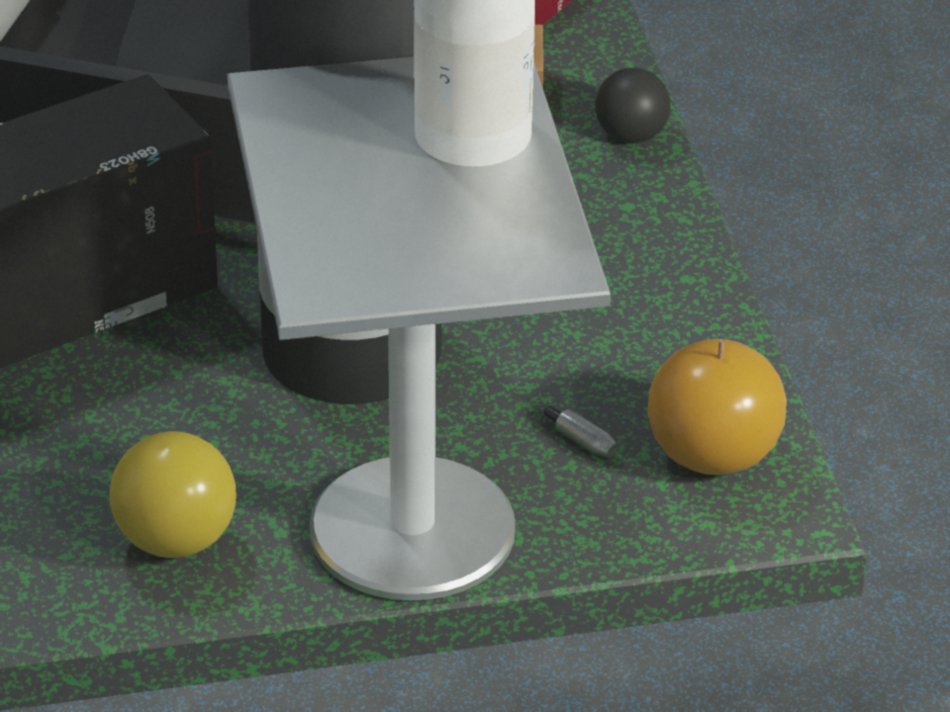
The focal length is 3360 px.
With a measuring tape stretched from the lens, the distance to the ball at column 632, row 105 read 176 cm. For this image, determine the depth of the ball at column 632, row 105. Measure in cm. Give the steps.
Depth = 176.0 cm, as given
No estimate is needed, so the answer is 176.0 cm.
